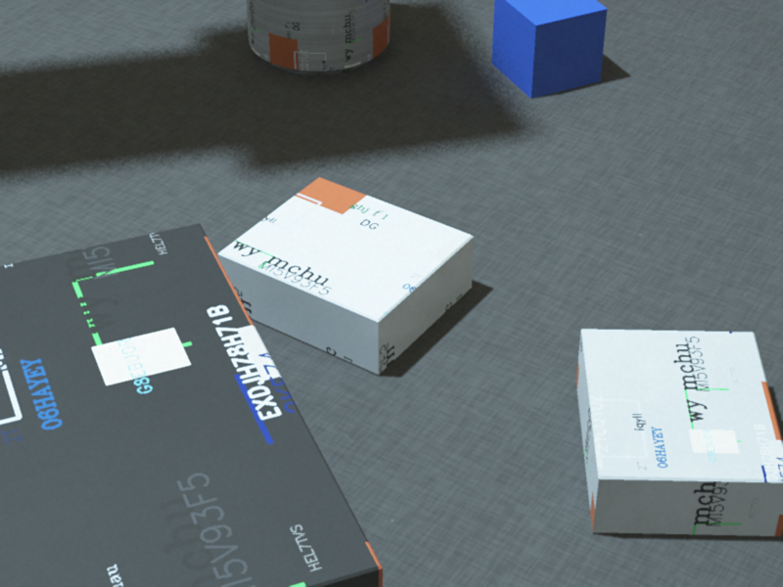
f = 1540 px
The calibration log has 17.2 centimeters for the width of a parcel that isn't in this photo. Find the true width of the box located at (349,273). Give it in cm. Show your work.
Distance ≈ 66.6 cm
Edges: (251, 228), (442, 312)
Size in pixels = √((442 - 251)² + (312 - 228)²) = 209 px
Physical size = distance · size in pixels / focal length = 66.6 · 209 / 1540 = 9.0 cm
